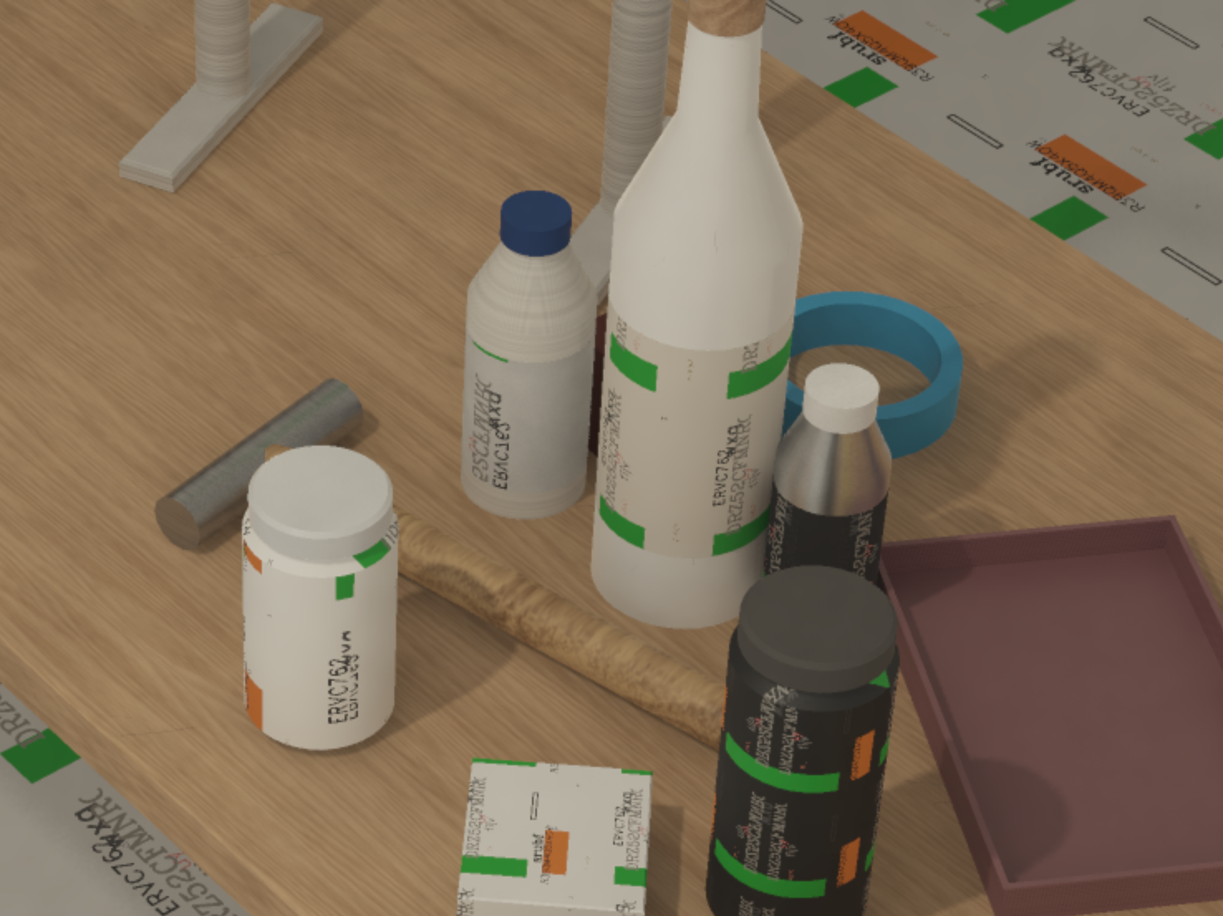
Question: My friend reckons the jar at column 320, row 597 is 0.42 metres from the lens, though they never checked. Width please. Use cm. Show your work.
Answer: Distance from the camera ≈ 157.3 cm
Edges: (244, 597), (395, 597)
Size in pixels = 395 − 244 = 151 px
Focal length ≈ 3930 px
Physical size = distance from the camera × size in pixels ÷ focal length = 157.3 × 151 ÷ 3930 = 6.0 cm
